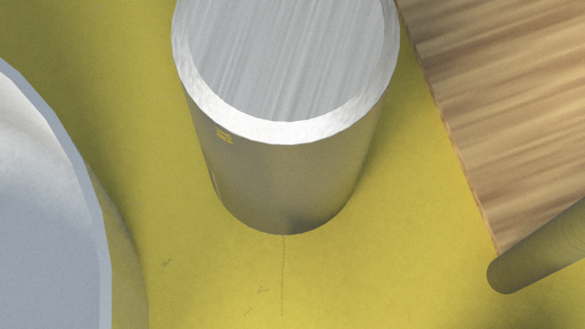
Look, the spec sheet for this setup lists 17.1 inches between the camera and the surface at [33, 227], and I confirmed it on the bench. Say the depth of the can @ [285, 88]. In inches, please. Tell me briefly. The depth of the can @ [285, 88] is 11.1 inches.
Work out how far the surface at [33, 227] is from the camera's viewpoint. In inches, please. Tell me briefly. The range from the camera to the surface at [33, 227] is 17.1 inches.
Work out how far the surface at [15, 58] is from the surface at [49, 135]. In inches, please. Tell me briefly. A string stretched from the surface at [15, 58] to the surface at [49, 135] would measure 2.9 inches.
